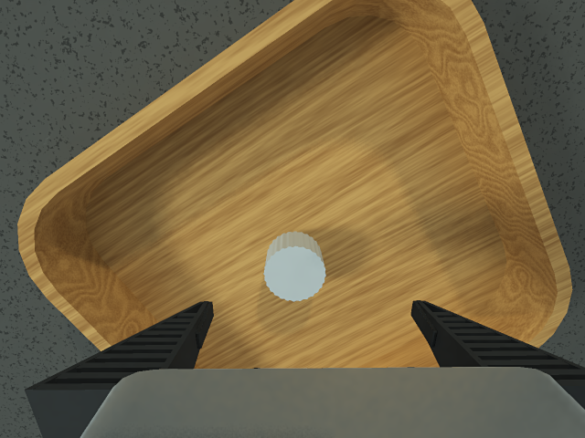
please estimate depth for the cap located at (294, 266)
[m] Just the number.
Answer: 0.16
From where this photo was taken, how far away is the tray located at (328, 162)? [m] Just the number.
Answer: 0.17
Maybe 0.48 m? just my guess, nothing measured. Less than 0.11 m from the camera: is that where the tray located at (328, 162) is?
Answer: no
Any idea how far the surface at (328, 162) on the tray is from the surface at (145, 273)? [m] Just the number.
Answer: 0.13
